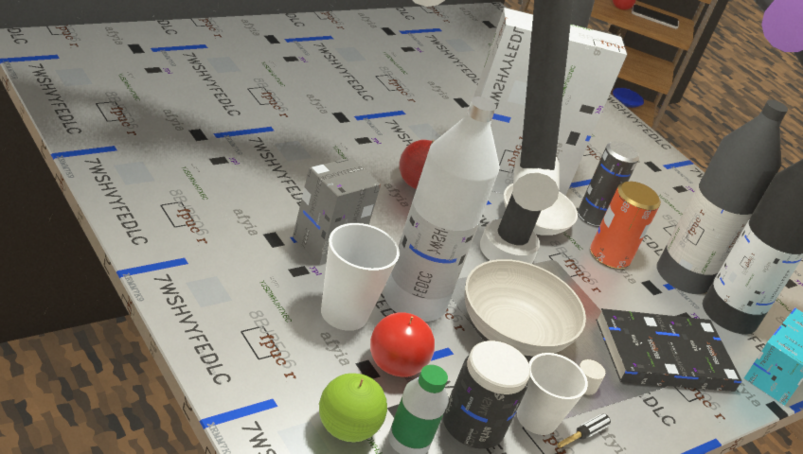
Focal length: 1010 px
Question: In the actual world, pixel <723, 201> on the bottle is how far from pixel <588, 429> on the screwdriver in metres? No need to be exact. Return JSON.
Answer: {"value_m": 0.4}

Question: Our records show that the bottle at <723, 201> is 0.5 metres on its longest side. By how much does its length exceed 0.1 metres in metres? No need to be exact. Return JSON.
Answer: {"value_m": 0.4}

